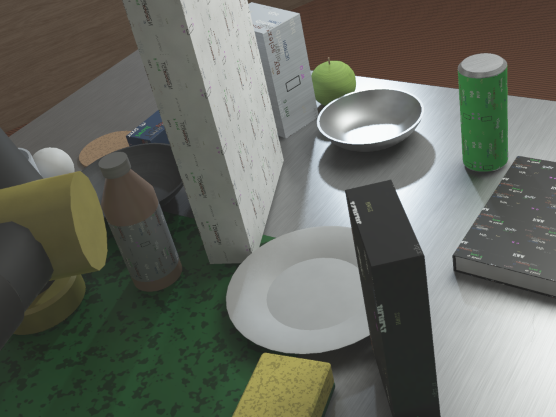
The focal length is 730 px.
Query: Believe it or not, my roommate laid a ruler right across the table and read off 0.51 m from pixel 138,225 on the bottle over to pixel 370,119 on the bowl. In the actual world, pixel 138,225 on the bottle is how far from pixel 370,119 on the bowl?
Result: 0.51 m
